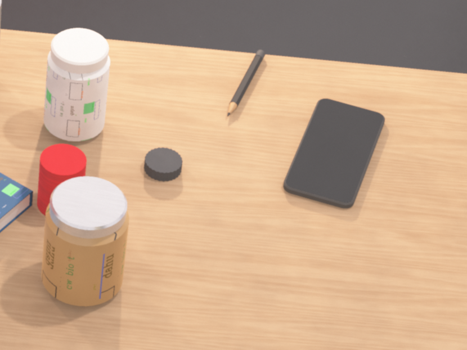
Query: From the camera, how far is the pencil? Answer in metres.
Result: ~2.27 meters.
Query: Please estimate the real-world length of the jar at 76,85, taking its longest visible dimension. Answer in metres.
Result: ~0.12 meters.
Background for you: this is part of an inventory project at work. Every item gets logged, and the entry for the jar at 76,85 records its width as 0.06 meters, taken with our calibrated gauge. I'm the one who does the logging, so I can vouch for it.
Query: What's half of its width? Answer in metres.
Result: 0.03 meters.
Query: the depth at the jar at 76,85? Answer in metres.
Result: ~2.02 meters.
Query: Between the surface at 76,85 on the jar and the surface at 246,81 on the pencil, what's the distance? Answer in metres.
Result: ~0.22 meters.
